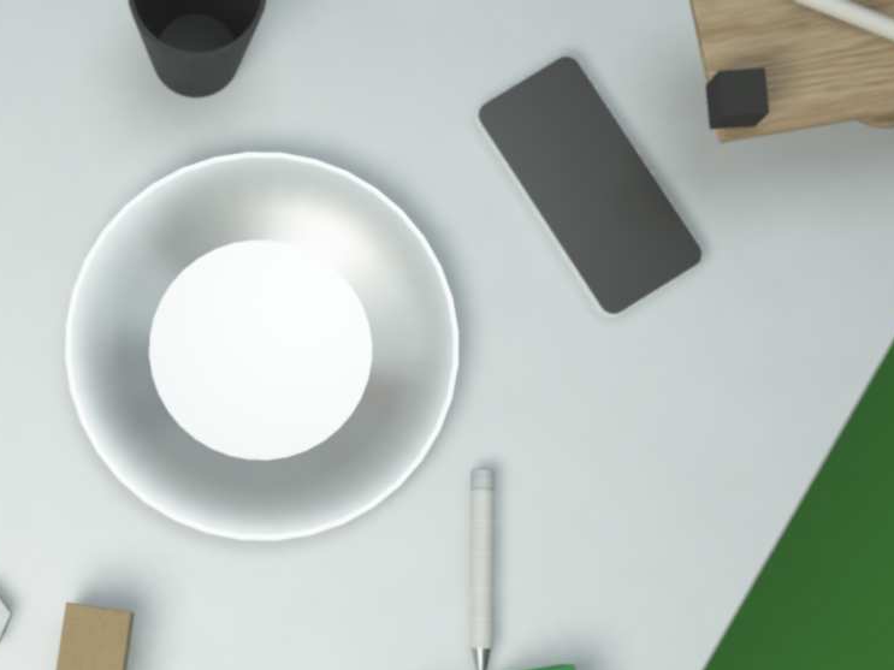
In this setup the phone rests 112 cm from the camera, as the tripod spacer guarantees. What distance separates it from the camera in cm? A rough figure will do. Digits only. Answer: 112
